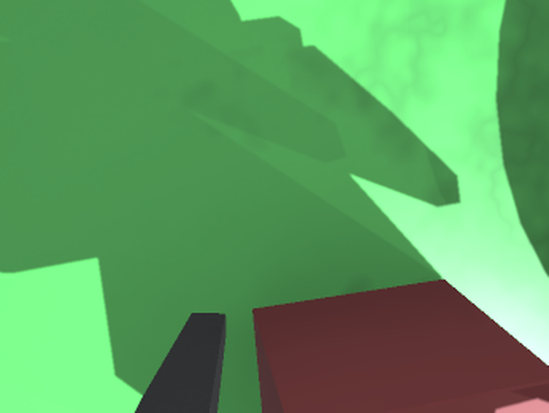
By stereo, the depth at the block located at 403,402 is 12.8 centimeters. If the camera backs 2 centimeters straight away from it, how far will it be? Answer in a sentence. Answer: It works out to 14.8 centimeters.
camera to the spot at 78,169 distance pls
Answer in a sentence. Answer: It's 16.3 centimeters away.
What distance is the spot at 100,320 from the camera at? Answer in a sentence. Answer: The depth is 17.4 centimeters.
